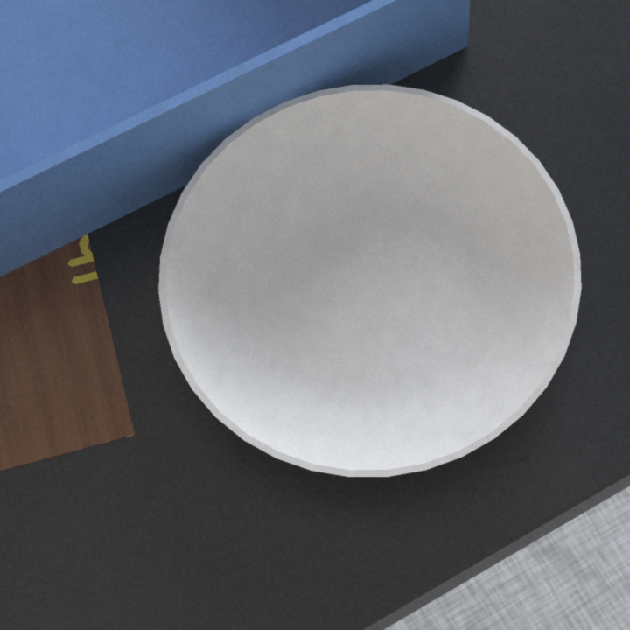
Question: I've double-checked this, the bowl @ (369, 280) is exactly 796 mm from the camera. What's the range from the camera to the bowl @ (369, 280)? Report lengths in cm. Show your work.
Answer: Depth = 79.6 cm (your figure)
No estimate is needed, so the answer is 79.6 cm.
